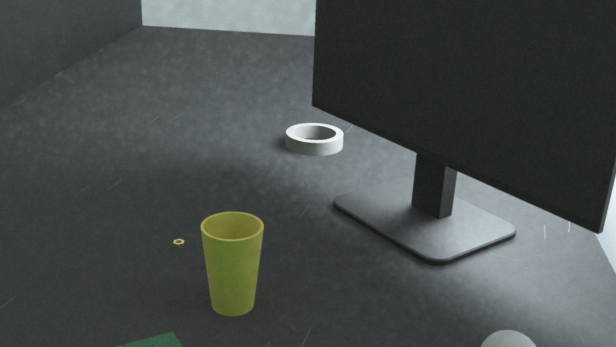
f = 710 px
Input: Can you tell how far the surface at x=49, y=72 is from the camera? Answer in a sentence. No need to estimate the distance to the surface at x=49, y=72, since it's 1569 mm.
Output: The range from the camera to the surface at x=49, y=72 is 1569 mm.
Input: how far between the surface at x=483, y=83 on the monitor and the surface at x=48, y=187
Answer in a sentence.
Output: Taking depth into account, the surface at x=483, y=83 on the monitor and the surface at x=48, y=187 are 644 mm apart.
